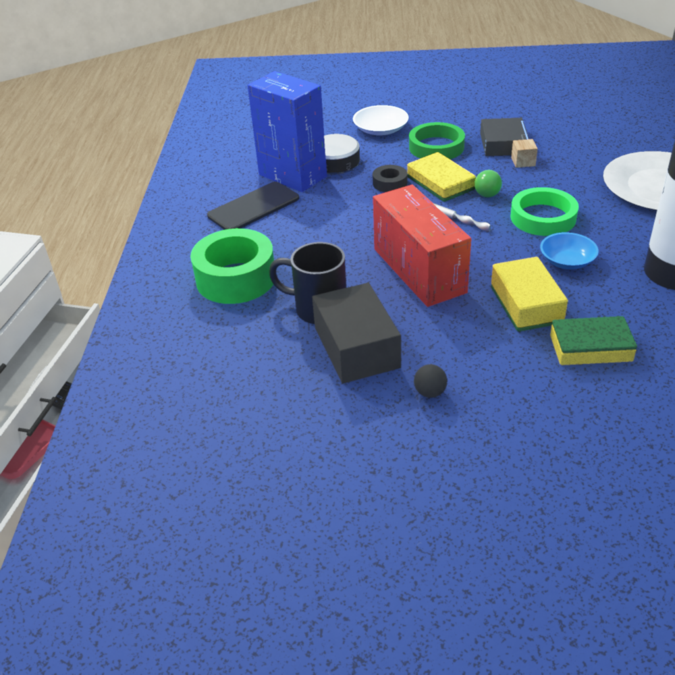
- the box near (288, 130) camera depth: 128.4 centimetres
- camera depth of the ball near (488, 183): 127.5 centimetres
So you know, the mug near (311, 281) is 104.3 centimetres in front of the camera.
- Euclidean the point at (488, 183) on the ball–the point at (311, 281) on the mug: 39.4 centimetres
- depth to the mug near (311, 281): 104.3 centimetres
